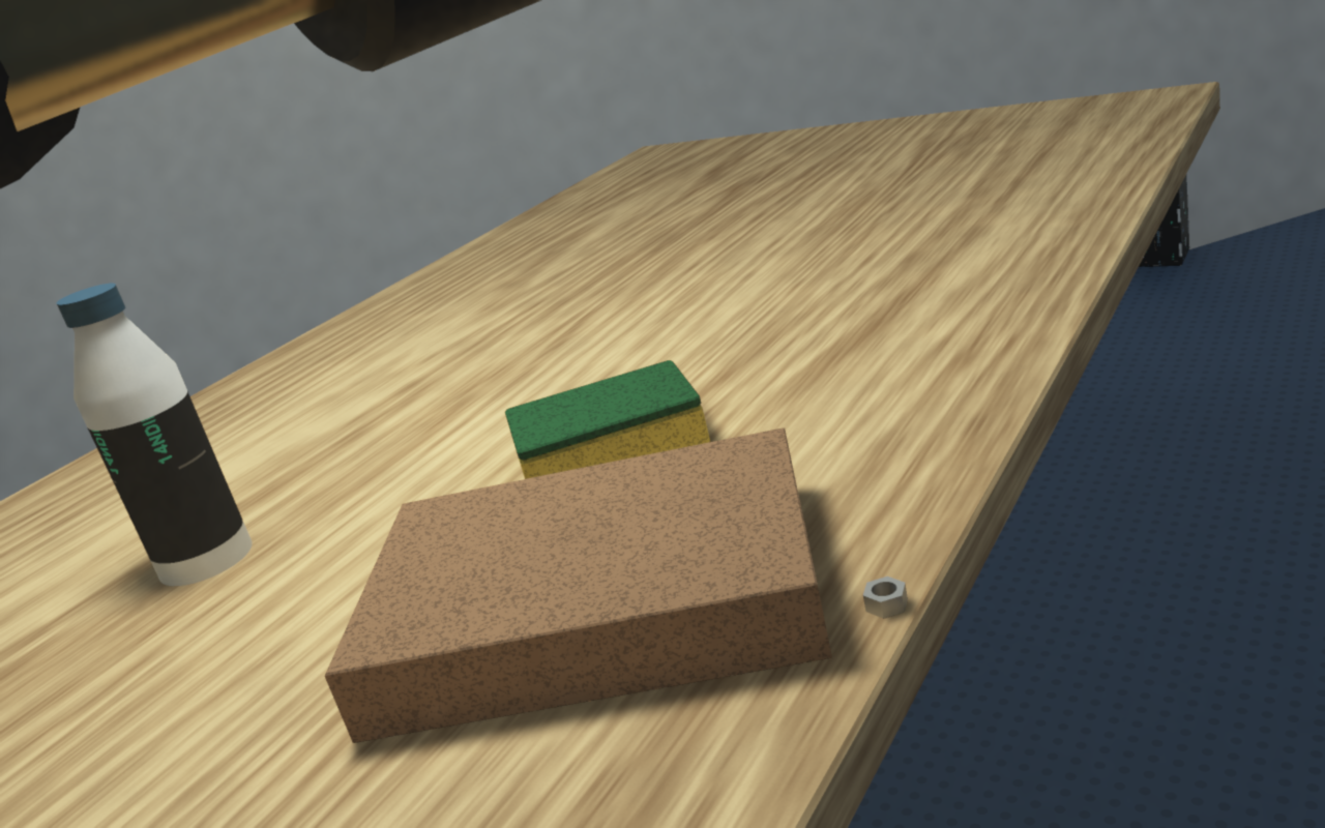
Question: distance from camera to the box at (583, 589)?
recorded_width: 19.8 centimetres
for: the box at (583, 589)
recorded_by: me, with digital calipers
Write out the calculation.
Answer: Actual size ~ 19.8 cm, as given
Endpoints: (342, 635), (807, 542)
Size in pixels = sqrt((807 - 342)**2 + (635 - 542)**2) = 474 px
Focal length ~ 1150 px
Distance from the camera = focal length * actual size / size in pixels = 1150 * 19.8 / 474 = 48.0 cm
